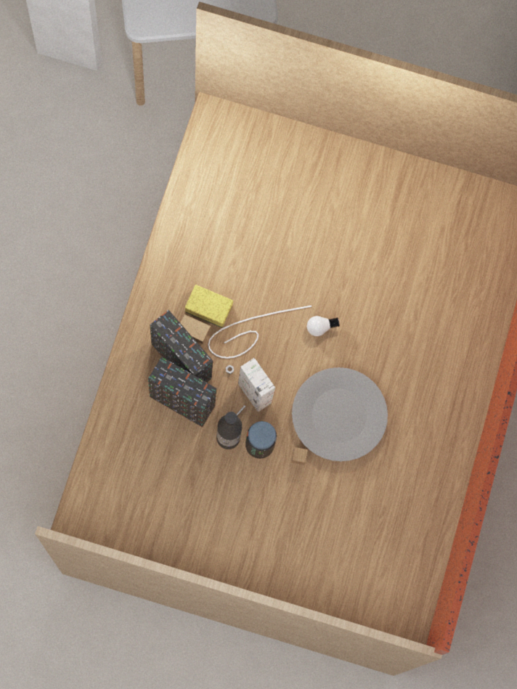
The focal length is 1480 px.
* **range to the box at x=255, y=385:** 3.58 meters
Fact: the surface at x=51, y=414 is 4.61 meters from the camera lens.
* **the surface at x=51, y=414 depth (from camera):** 4.61 meters
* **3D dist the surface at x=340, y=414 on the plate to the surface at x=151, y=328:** 0.56 meters
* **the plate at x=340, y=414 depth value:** 3.95 meters
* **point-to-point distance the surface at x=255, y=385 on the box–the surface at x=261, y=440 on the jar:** 0.14 meters
